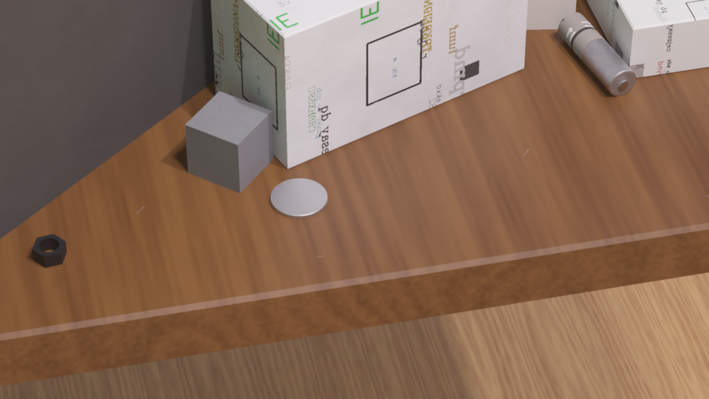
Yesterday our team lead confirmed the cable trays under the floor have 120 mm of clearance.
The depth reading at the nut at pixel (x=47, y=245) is 1023 mm.
